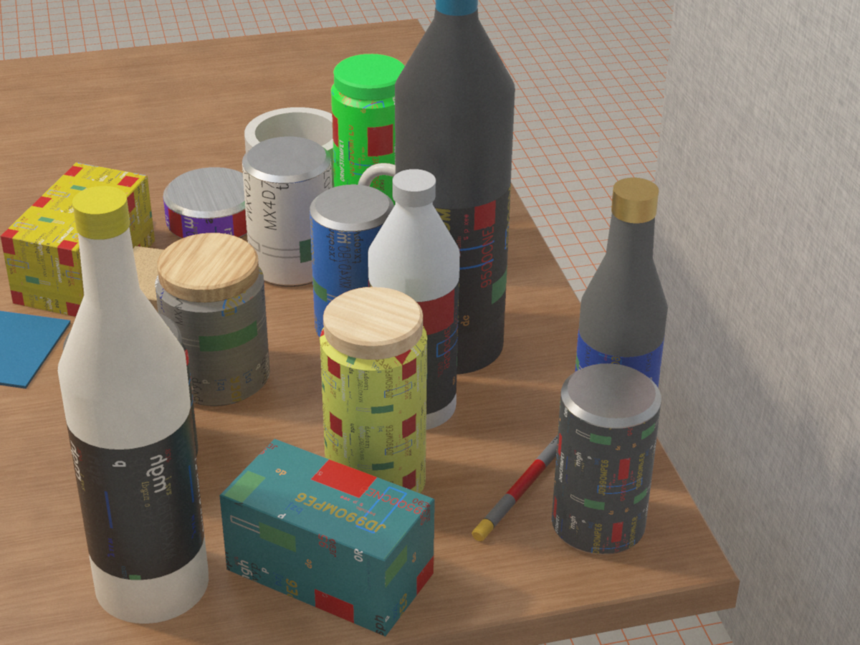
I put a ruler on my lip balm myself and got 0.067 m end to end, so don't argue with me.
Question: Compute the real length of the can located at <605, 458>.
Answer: Approximately 0.133 m

